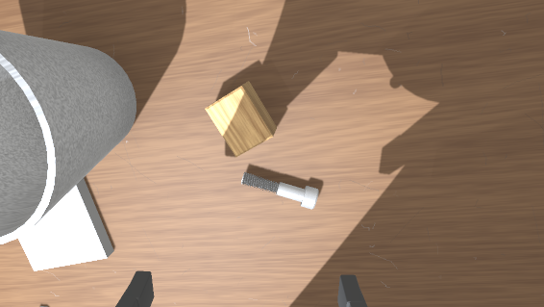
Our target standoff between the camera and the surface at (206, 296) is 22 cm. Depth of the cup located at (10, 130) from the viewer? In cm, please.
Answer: 20.7 cm
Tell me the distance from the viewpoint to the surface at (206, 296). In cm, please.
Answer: 26.1 cm
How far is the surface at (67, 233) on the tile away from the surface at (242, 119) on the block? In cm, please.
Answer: 14.6 cm
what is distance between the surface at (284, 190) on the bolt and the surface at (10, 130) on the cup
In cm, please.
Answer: 15.4 cm
